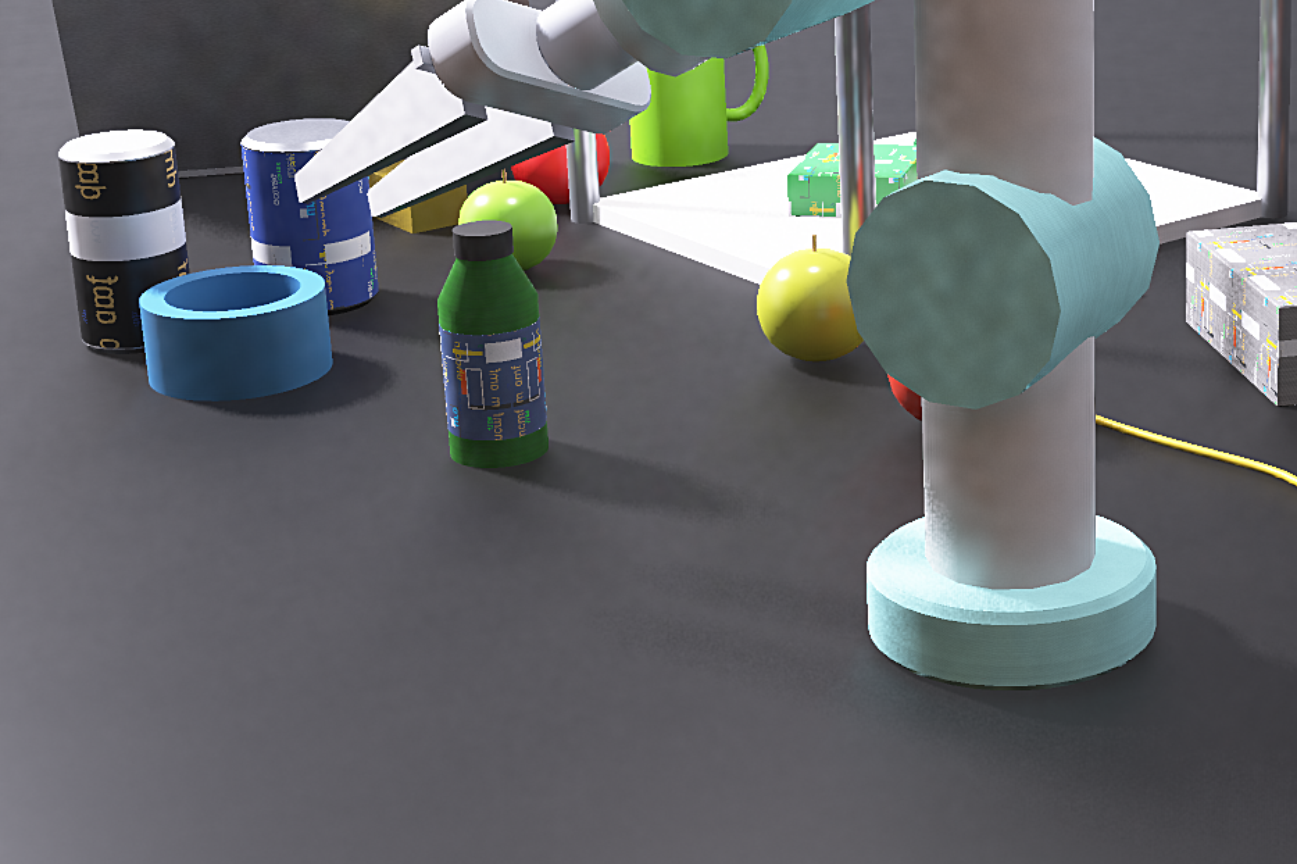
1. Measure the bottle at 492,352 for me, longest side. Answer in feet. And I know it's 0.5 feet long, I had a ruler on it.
0.5
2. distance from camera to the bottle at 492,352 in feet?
4.9
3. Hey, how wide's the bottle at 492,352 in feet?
0.2
